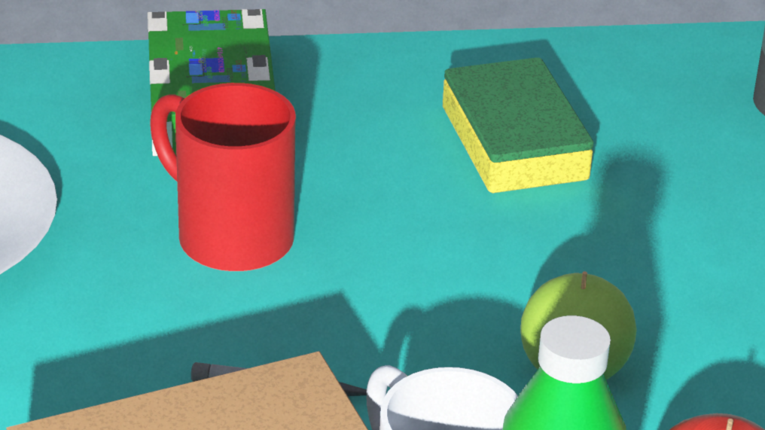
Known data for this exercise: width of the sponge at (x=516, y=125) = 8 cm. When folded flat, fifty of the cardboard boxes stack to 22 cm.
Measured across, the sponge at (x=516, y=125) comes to 8 cm.
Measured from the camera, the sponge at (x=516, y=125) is 140 cm away.
